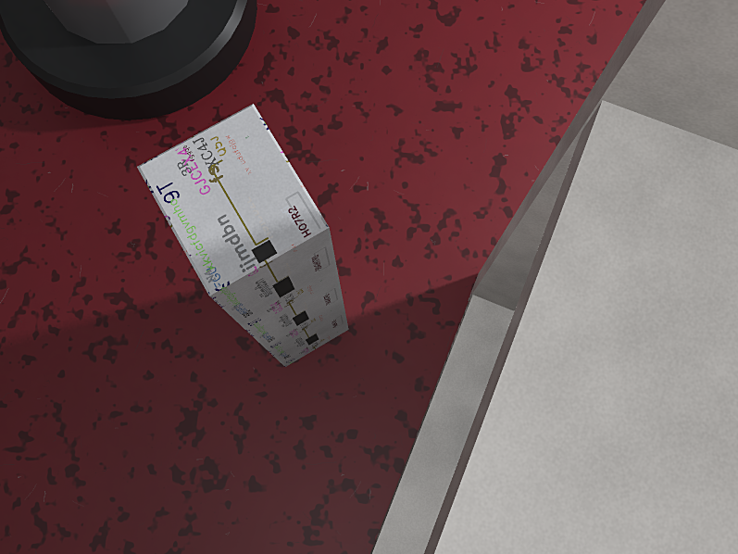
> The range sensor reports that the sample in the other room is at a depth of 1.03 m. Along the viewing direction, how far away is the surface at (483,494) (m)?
0.149 metres
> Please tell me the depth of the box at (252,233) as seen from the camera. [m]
0.212 metres
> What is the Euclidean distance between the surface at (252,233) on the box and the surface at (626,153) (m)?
0.104 metres
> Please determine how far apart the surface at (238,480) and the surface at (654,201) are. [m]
0.281 metres
